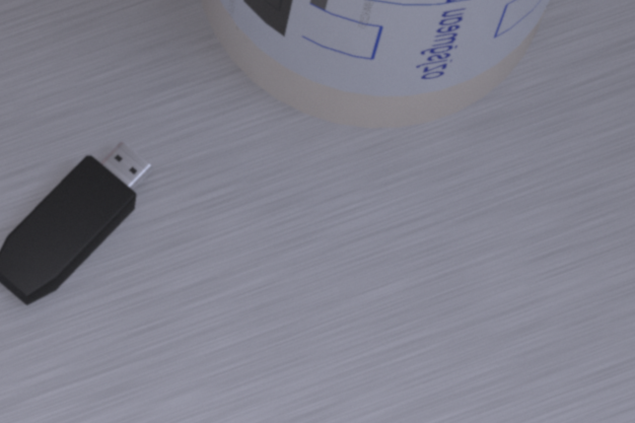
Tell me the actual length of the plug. 3.7 centimetres
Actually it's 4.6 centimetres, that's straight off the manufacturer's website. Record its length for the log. 4.6 centimetres
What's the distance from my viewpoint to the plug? 73.2 centimetres
